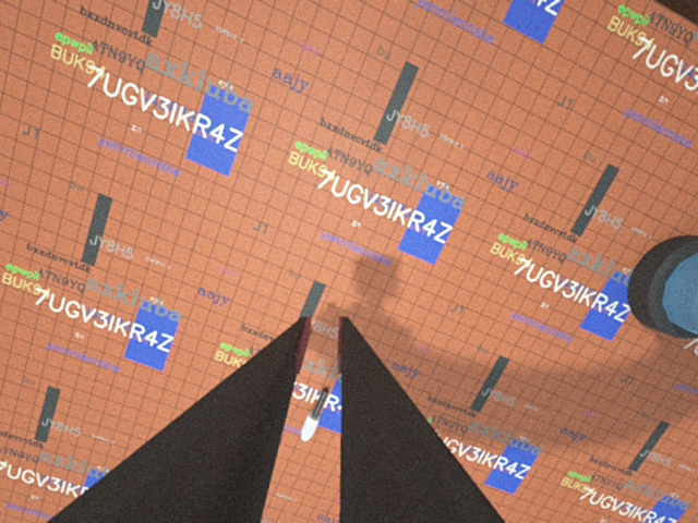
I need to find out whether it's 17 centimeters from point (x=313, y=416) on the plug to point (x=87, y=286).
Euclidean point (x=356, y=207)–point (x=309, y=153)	6 centimeters.
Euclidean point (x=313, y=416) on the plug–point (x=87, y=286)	23 centimeters.
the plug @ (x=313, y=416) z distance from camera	25 centimeters.
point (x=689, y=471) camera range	28 centimeters.
